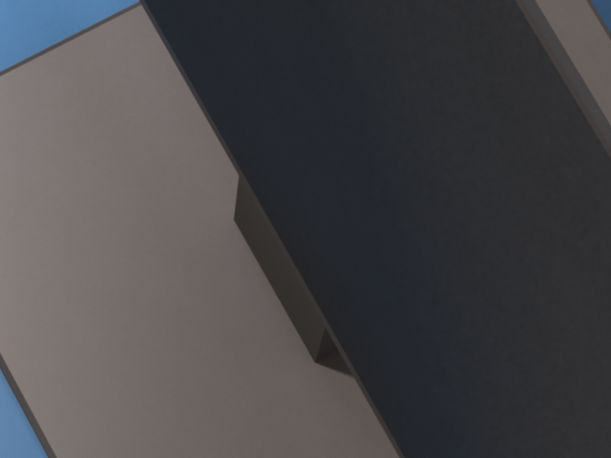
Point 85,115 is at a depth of 0.904 meters.
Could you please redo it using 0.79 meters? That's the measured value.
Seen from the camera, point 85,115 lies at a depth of 0.79 meters.
